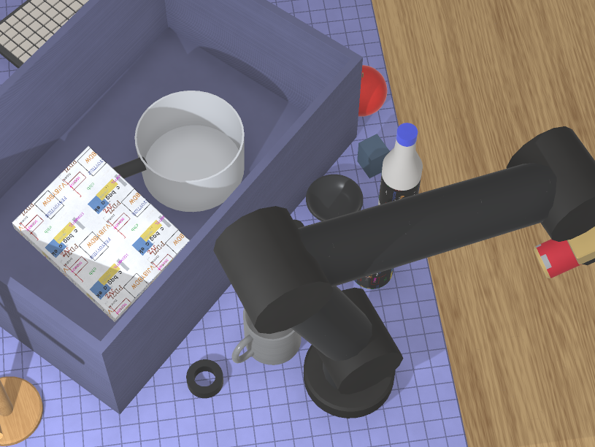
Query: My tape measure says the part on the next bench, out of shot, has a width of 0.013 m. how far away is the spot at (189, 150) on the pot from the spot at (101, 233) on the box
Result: 0.29 m
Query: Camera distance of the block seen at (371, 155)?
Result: 2.12 m
